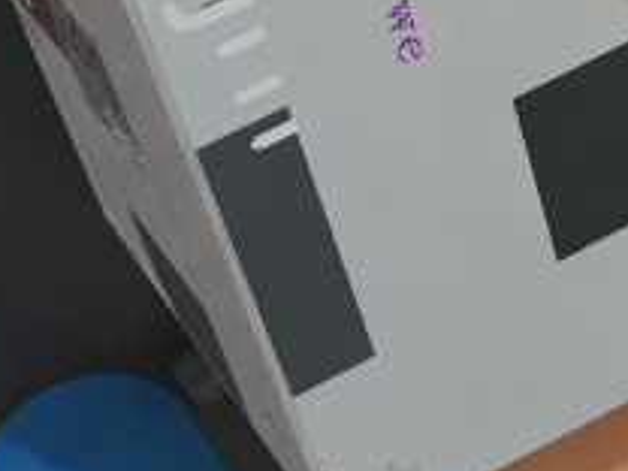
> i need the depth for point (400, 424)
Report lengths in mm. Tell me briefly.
The camera depth at point (400, 424) is 145 millimeters.
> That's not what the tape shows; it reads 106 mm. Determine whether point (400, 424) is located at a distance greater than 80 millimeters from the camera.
Yep
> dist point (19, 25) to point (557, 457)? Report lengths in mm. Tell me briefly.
Going straight from point (19, 25) to point (557, 457) covers 62 millimeters.
